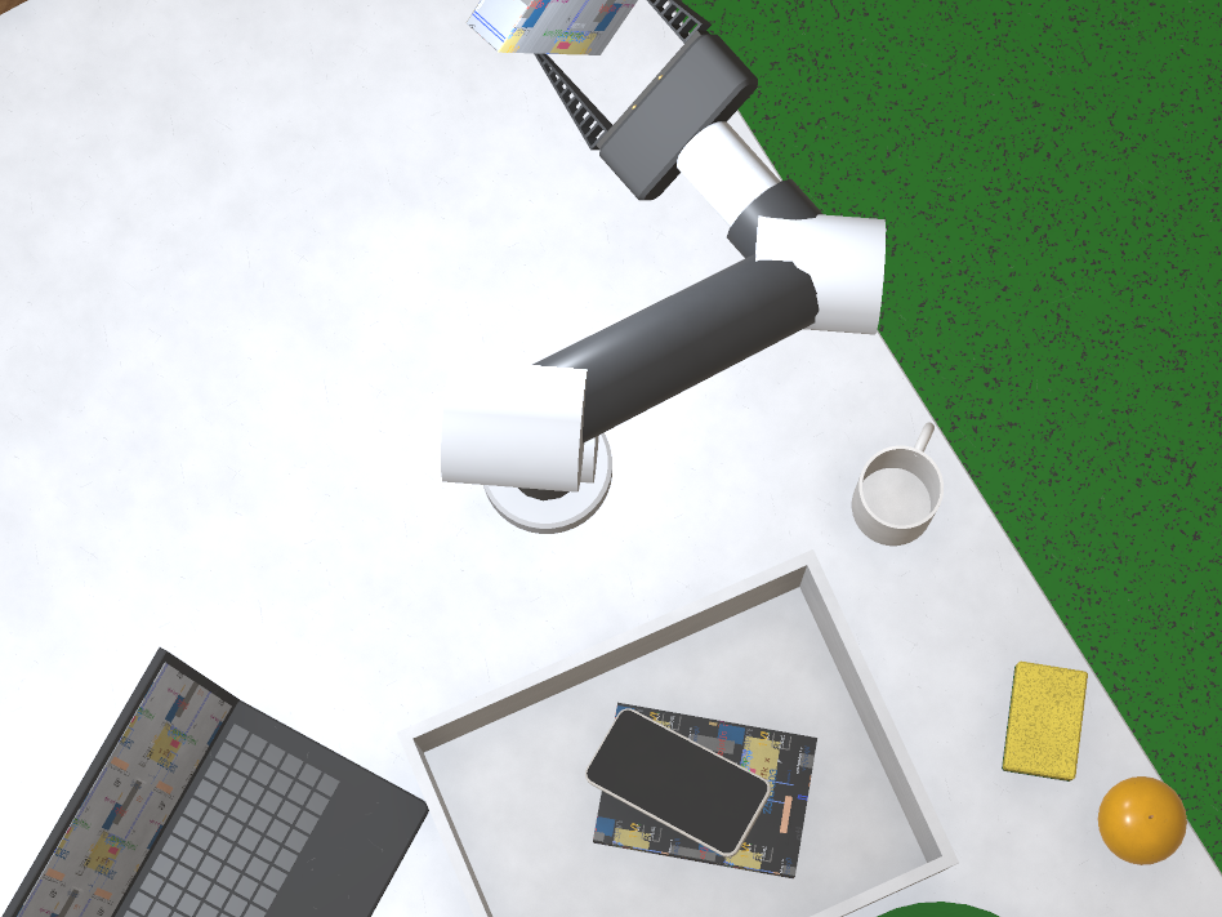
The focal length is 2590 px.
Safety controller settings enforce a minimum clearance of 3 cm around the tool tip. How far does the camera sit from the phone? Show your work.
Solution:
Actual size ~ 15.8 cm
Endpoints: (602, 741), (753, 822)
Size in pixels = sqrt((753 - 602)**2 + (822 - 741)**2) = 171 px
Distance from the camera = focal length * actual size / size in pixels = 2590 * 15.8 / 171 = 239.3 cm
